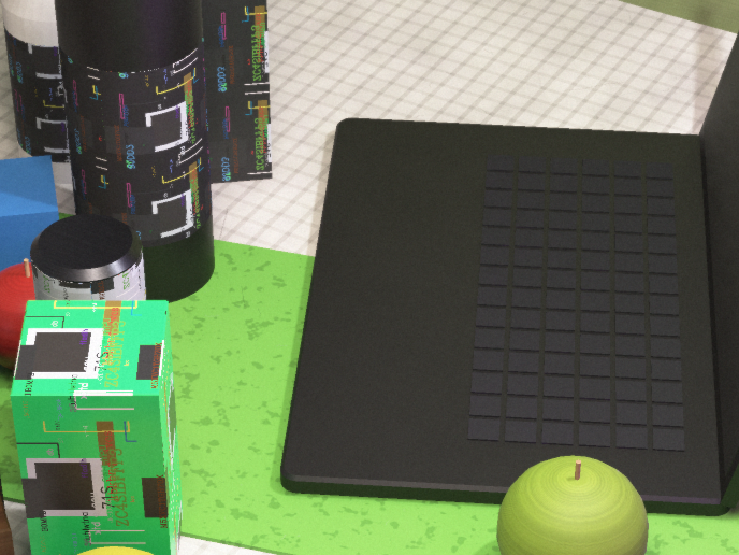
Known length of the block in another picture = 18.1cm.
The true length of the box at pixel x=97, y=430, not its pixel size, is 11.4cm.
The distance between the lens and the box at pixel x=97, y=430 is 99.1cm.
